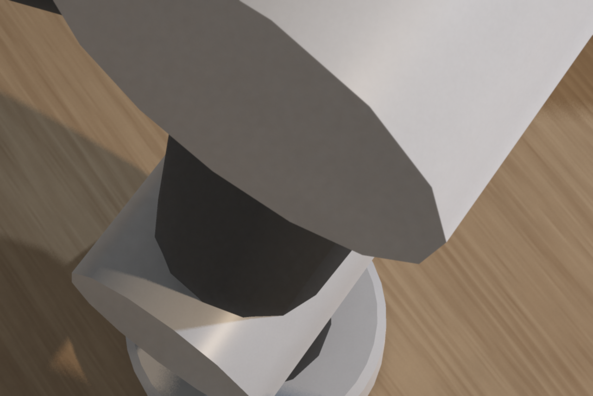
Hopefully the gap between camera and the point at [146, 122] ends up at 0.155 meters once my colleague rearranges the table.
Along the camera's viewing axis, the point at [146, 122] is 0.706 meters out.
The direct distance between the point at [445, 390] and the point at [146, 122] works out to 0.199 meters.
